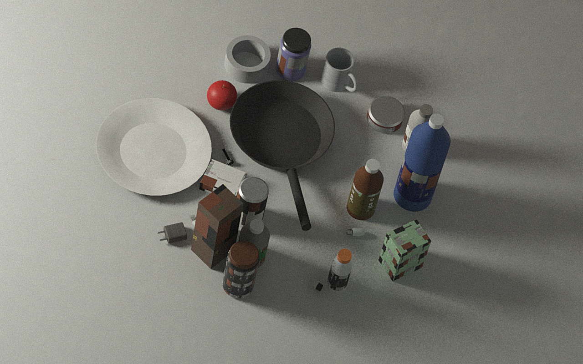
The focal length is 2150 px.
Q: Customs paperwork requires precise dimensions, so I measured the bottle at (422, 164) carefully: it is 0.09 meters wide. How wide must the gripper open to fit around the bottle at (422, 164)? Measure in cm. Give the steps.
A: Physical span: about 9.0 cm (given)
There's nothing to calculate: the width is 9.0 cm.
